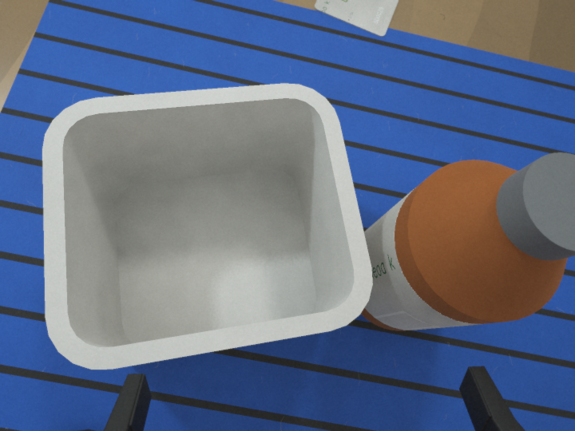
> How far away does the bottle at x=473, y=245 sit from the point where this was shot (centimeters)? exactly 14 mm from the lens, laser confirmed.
14 mm can't be right. It looks like about 14 cm.
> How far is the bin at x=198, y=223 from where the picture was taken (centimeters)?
25 cm
